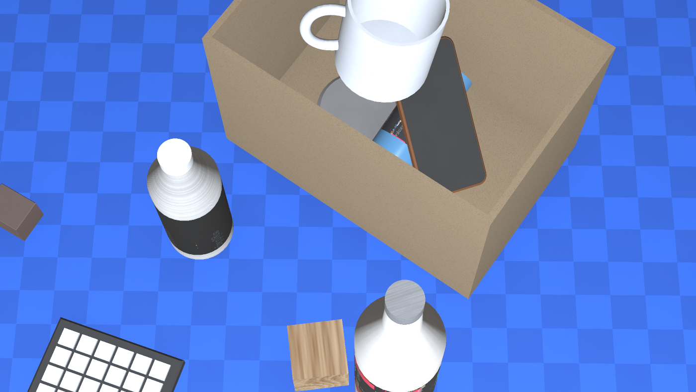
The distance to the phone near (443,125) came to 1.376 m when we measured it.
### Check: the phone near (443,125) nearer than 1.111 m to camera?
no

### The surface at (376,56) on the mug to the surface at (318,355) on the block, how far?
0.337 m

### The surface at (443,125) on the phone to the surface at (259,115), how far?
0.202 m

